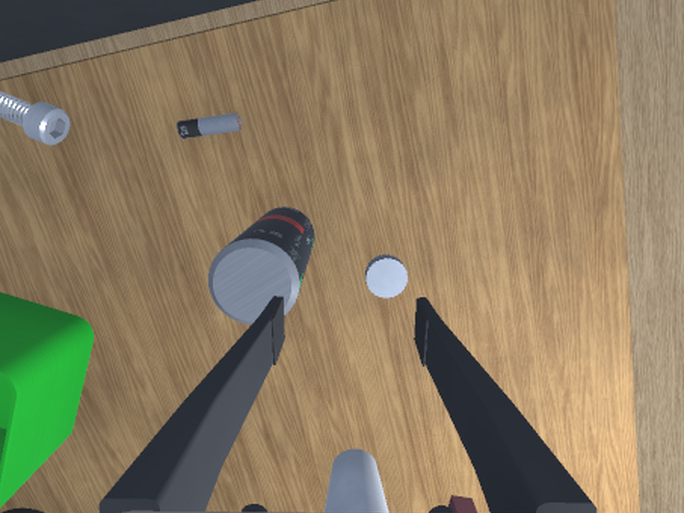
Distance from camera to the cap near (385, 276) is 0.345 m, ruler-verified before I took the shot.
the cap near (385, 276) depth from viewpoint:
0.345 m
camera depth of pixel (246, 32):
0.302 m
